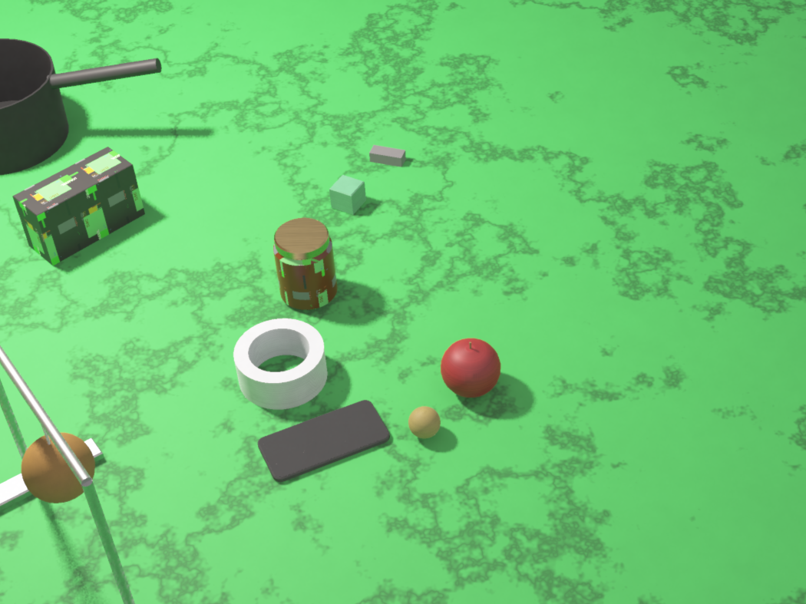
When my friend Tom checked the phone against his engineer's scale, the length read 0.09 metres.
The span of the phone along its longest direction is 0.09 metres.
